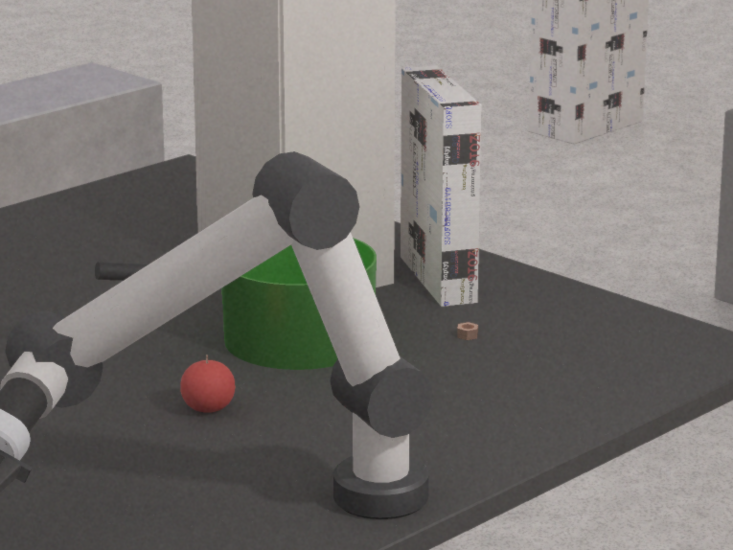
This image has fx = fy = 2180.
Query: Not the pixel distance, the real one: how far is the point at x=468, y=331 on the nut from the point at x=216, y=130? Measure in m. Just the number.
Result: 0.47
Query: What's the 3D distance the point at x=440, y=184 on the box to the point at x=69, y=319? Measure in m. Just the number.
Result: 0.71
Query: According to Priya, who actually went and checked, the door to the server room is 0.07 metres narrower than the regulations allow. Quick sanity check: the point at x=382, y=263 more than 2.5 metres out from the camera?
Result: Yes.
